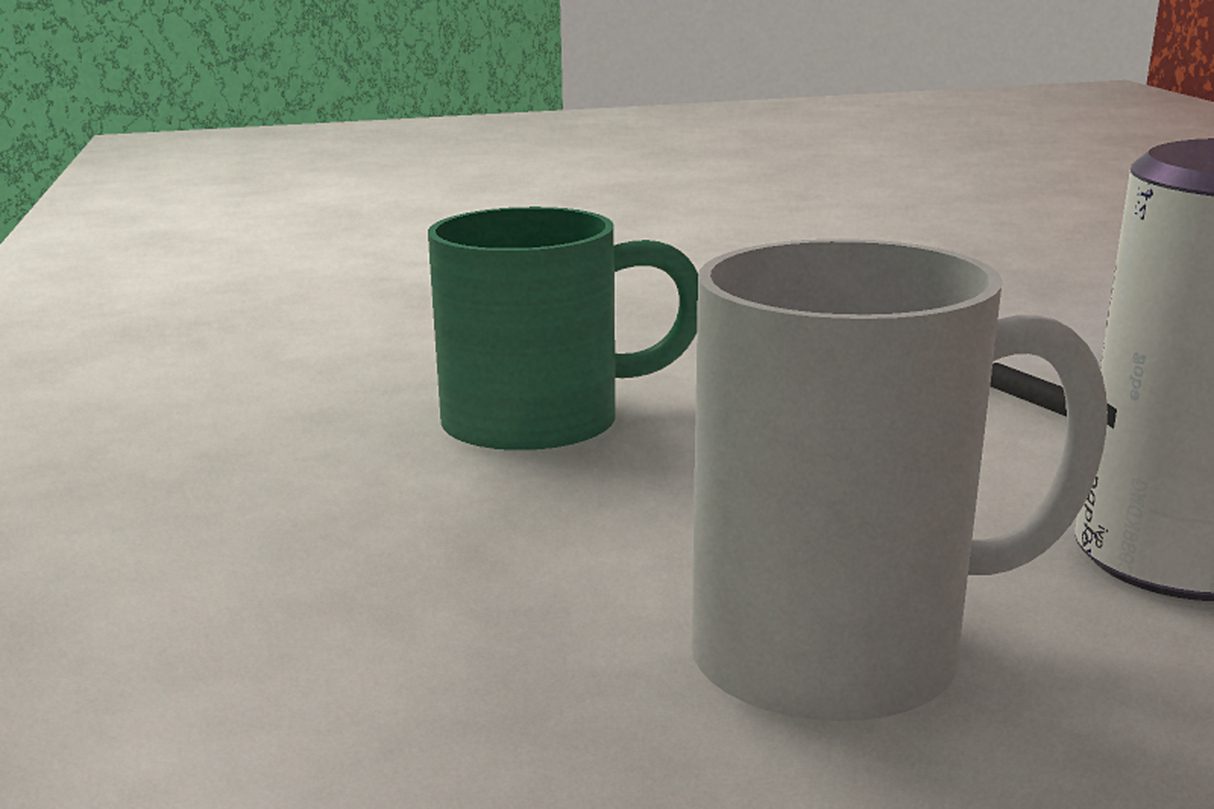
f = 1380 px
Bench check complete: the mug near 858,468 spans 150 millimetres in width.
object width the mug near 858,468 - 150 millimetres
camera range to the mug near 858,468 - 448 millimetres
